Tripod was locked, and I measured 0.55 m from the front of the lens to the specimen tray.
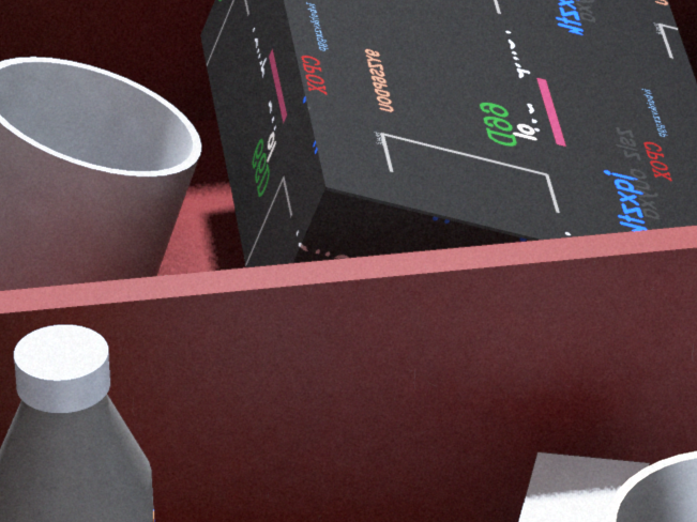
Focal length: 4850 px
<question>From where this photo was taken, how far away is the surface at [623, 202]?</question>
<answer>Its depth is about 1.75 m.</answer>
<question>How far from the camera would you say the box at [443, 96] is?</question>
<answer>Its depth is about 1.77 m.</answer>
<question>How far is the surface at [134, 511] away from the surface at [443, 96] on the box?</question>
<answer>Looks like 0.27 m.</answer>
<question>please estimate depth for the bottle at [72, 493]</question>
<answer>About 1.55 m from the camera.</answer>
